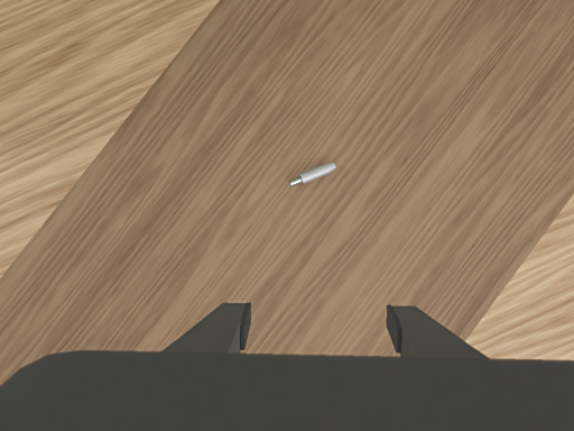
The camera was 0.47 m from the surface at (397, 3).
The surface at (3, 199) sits 0.457 m from the camera.
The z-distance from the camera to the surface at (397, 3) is 0.47 m.
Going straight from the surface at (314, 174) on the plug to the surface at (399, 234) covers 0.091 m.
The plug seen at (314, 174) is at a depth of 0.452 m.
